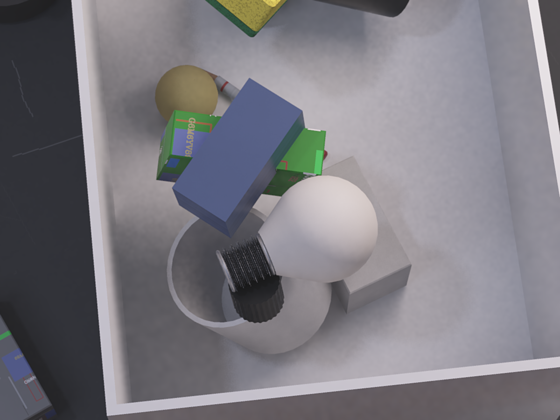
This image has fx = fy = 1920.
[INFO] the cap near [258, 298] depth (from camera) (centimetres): 106.5
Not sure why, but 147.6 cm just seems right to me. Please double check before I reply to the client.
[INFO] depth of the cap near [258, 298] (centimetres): 106.5
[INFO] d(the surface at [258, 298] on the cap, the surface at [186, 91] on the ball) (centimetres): 18.8
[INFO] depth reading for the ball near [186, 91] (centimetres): 119.9
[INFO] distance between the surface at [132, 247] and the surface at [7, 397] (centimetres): 12.9
